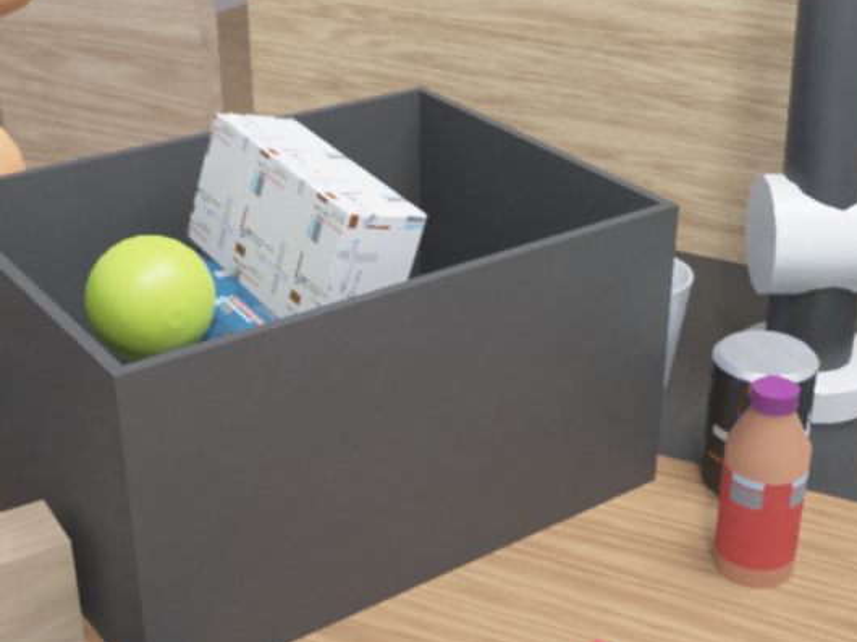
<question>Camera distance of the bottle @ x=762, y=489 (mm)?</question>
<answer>Its depth is about 911mm.</answer>
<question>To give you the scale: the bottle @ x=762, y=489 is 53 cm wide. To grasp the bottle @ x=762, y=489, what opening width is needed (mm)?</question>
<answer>Roughly 53mm. The 53 cm figure must have the wrong number or unit.</answer>
